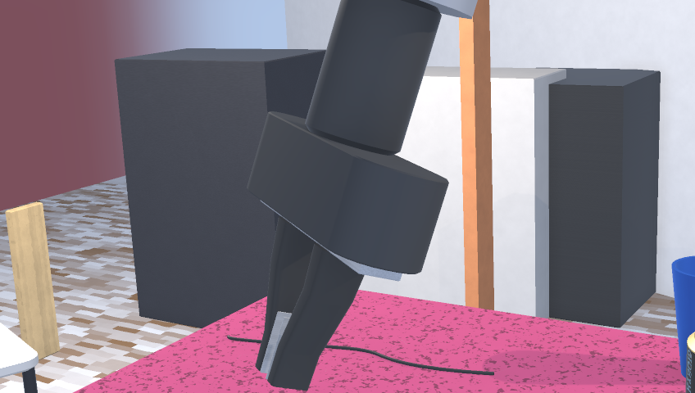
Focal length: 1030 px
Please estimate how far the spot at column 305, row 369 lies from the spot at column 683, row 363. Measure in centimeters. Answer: The Euclidean distance from the spot at column 305, row 369 to the spot at column 683, row 363 measures 44.2cm.
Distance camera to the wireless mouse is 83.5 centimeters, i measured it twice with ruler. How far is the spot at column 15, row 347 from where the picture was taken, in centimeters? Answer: The camera sees the spot at column 15, row 347 at a depth of 232.8cm.
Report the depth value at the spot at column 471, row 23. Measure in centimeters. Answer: The spot at column 471, row 23 sits 278.8cm from the camera.
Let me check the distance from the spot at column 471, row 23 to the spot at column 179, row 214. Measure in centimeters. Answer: Straight-line distance, the spot at column 471, row 23 to the spot at column 179, row 214: 137.4cm.
